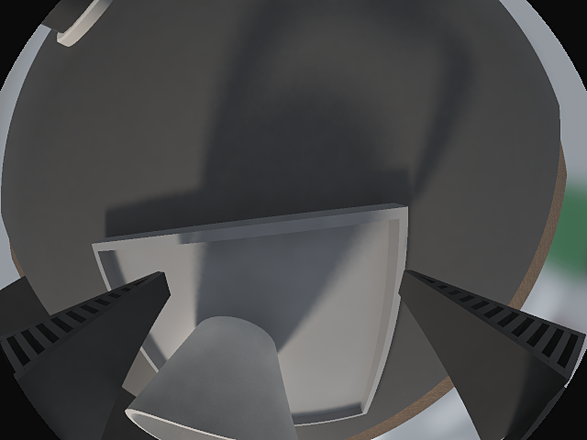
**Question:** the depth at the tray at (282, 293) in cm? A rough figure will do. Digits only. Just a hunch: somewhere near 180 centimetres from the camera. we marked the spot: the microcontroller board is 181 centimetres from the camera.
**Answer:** 11

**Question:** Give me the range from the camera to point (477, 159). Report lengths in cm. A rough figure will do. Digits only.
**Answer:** 10

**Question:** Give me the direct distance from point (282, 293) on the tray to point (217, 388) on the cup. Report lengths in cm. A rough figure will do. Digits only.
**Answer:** 6

